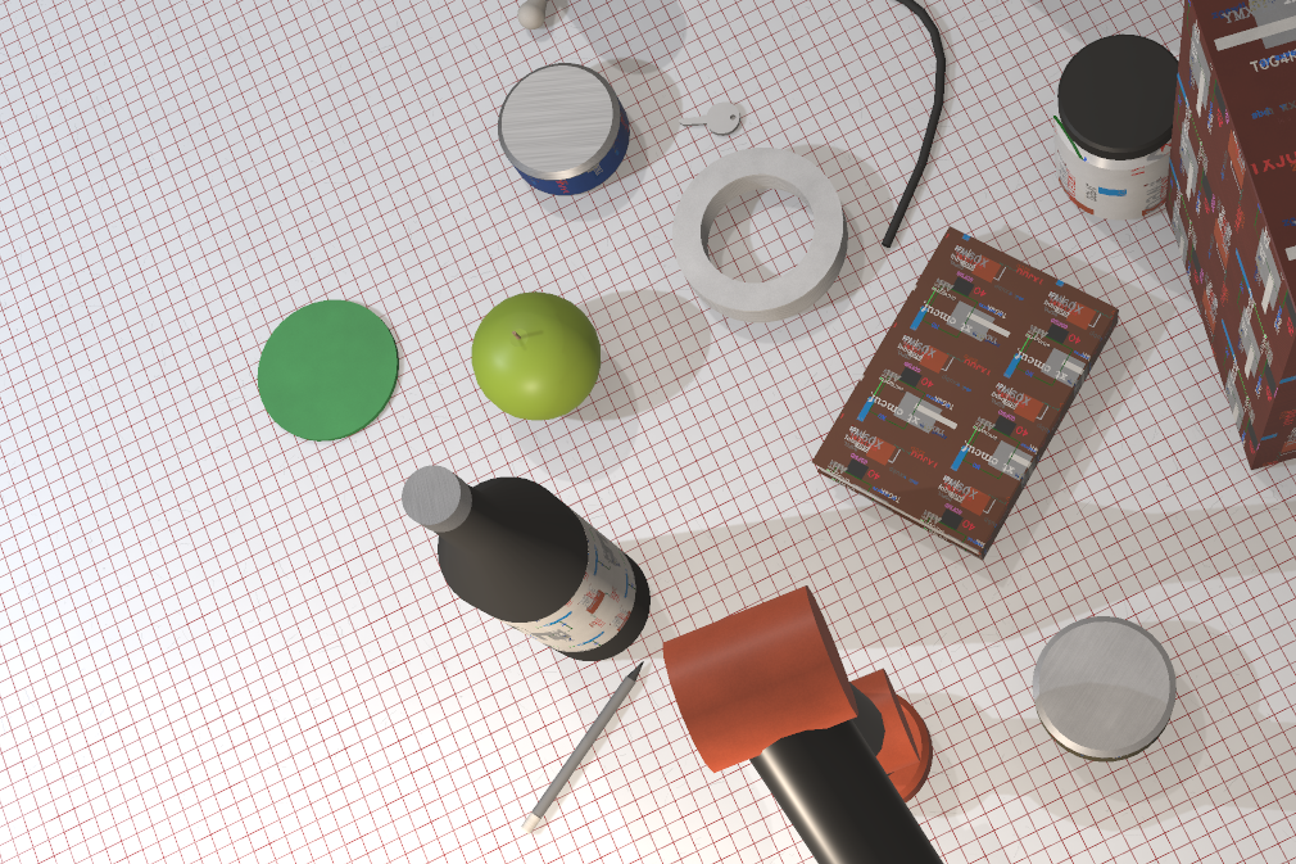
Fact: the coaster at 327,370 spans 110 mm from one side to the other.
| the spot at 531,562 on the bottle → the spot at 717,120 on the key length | 452 mm |
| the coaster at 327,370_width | 110 mm |
